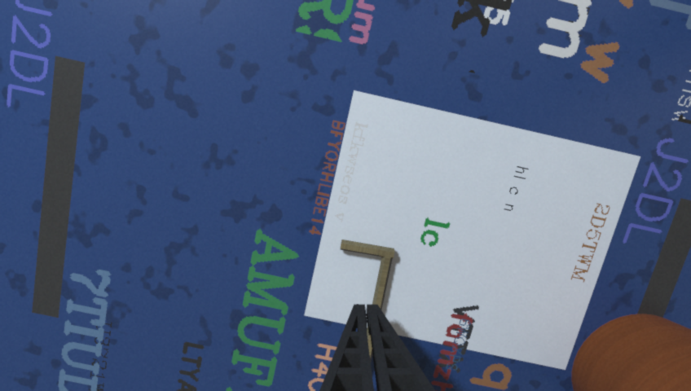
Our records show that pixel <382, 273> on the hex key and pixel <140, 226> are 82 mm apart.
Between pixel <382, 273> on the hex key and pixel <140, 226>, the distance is 82 mm.
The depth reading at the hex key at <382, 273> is 129 mm.
